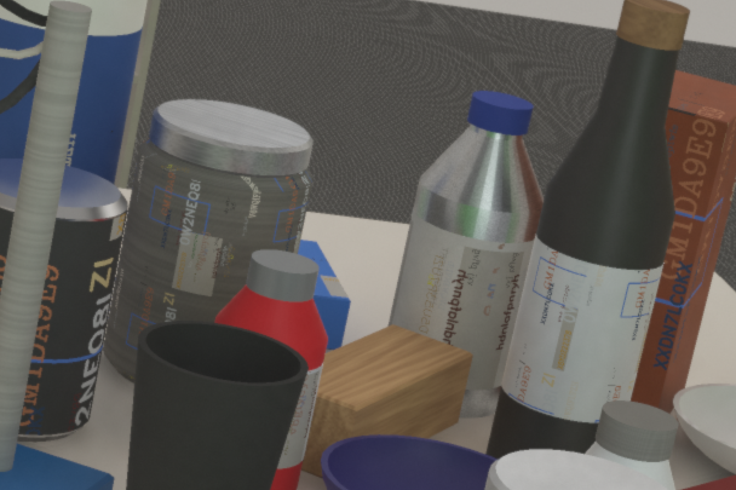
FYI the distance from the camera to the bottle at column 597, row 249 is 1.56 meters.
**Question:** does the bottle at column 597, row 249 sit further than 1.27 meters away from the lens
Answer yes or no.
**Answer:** Yes

